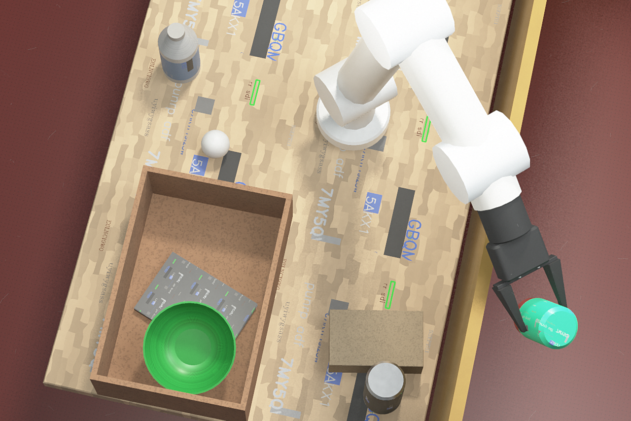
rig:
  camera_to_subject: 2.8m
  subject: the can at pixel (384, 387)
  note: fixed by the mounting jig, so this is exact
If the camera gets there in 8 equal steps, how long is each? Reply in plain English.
That comes to 0.35m.
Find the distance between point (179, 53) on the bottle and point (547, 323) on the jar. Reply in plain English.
I get 0.83m.
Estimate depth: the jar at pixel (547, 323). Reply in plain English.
Depth: 2.57m.
